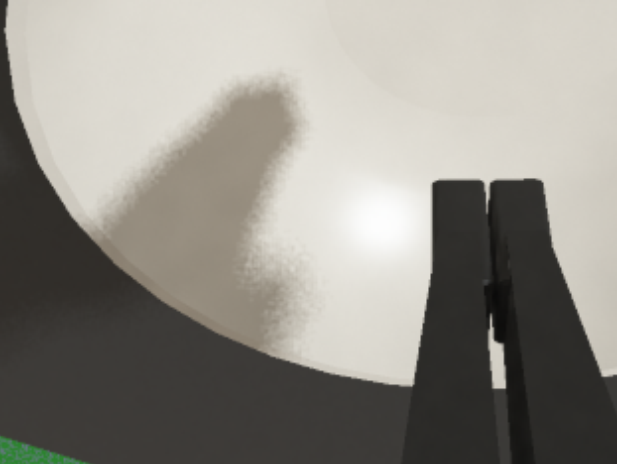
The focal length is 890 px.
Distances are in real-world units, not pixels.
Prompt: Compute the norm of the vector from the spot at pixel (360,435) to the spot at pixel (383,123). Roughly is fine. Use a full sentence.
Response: As the crow flies, the spot at pixel (360,435) to the spot at pixel (383,123) is 16 centimeters.

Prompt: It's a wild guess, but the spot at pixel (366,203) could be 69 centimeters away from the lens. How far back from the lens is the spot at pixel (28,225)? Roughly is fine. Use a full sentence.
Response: The distance from the camera to the spot at pixel (28,225) is 25 centimeters.

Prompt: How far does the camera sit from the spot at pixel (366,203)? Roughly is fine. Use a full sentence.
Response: The depth of the spot at pixel (366,203) is 22 centimeters.

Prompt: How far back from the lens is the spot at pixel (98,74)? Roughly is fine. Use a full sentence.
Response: Along the camera's viewing axis, the spot at pixel (98,74) is 17 centimeters out.

